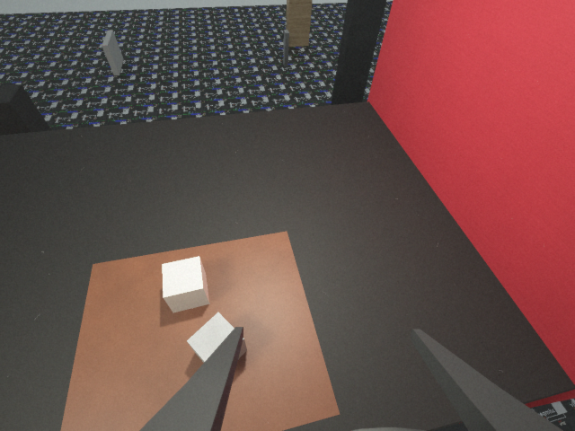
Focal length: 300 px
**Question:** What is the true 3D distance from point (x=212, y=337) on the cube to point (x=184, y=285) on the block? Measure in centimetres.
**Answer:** 9.5 cm

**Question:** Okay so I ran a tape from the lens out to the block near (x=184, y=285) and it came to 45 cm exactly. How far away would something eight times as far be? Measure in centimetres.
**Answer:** 360 cm

